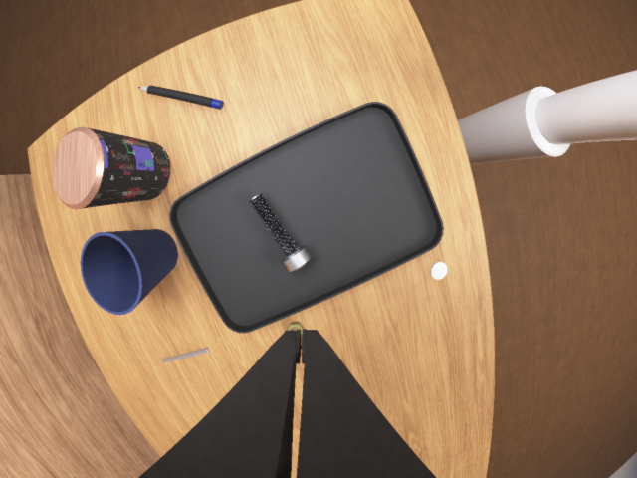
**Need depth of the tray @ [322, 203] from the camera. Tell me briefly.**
291 millimetres, roughly.

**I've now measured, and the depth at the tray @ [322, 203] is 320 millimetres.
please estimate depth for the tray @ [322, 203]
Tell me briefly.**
That's 320 millimetres.

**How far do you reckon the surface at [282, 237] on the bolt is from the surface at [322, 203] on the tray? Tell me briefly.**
I get 59 millimetres.

